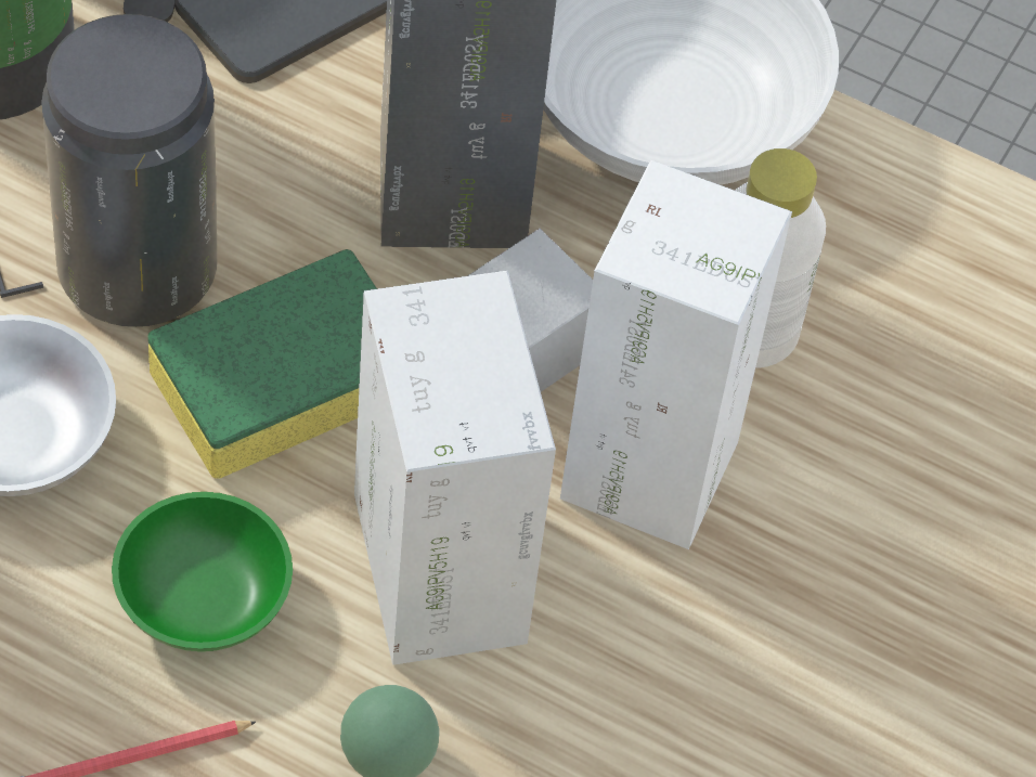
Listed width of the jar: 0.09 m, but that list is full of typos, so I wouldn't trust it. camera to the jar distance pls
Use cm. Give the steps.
True span ≈ 7.5 cm
Endpoints: (49, 177), (214, 162)
Span in the image = √((214 − 49)² + (177 − 162)²) = 166 px
Focal length ≈ 3160 px
Distance from the camera = focal length × true span / span in the image = 3160 × 7.5 / 166 = 142.8 cm
